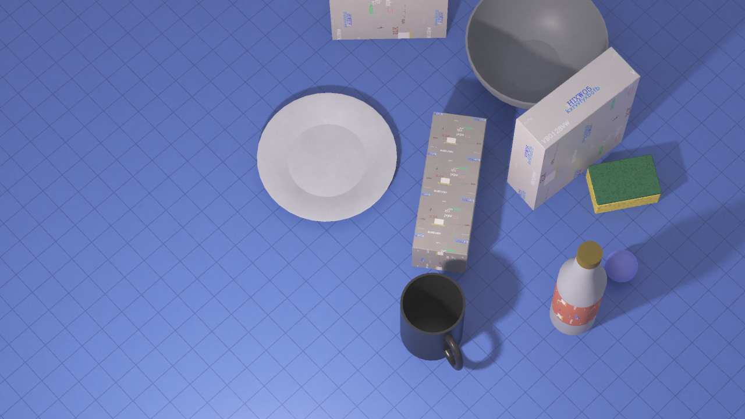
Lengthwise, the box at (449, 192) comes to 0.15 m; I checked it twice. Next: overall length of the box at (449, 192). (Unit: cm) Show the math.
Physical span ≈ 15.0 cm (as stated)
No estimate is needed, so the answer is 15.0 cm.
